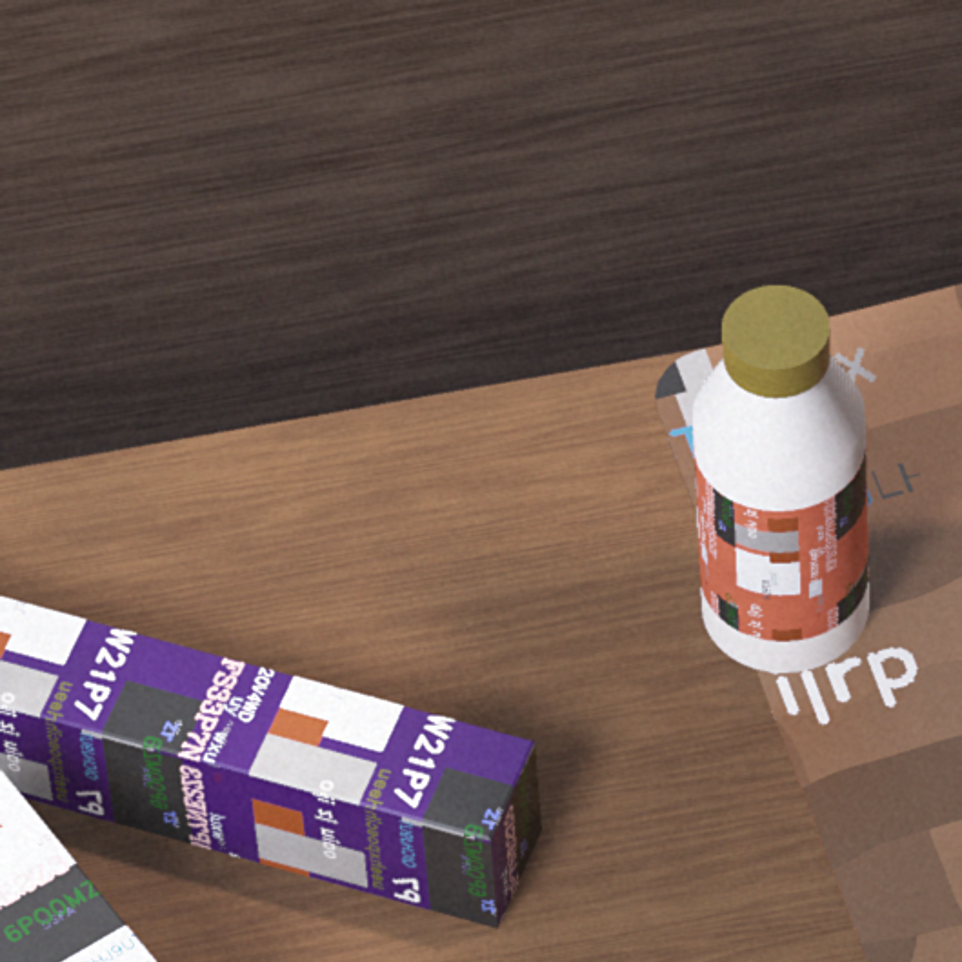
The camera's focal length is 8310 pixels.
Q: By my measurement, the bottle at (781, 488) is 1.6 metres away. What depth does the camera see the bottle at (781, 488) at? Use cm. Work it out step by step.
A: Depth ≈ 160.0 cm (as stated)
So the depth is 160.0 cm.
